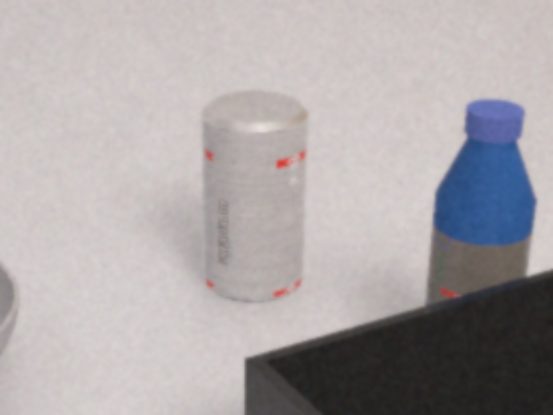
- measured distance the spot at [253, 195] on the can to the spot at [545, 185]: 311 mm.
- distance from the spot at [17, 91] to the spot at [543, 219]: 506 mm.
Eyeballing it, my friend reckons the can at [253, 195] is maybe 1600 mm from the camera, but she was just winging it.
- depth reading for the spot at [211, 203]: 764 mm.
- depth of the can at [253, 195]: 747 mm.
